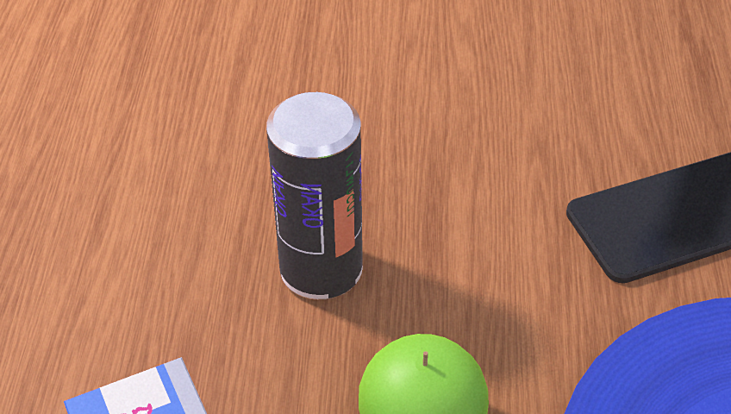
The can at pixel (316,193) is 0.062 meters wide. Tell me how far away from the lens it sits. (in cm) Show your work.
Physical size ≈ 6.2 cm, as given
Edges: (273, 196), (361, 195)
Size in the image = √((361 - 273)² + (196 - 195)²) = 88 px
Focal length ≈ 1190 px
Distance = focal length × physical size / size in the image = 1190 × 6.2 / 88 = 83.8 cm
